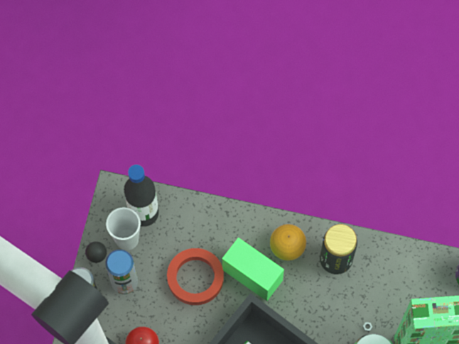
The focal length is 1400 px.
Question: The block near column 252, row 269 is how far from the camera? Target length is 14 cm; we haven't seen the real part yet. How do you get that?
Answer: Actual size ≈ 11.8 cm
Edge pixels: (227, 251), (277, 286)
Apparent size = √((277 - 227)² + (286 - 251)²) = 61 px
Distance from the camera = focal length · actual size / apparent size = 1400 · 11.8 / 61 = 270.8 cm
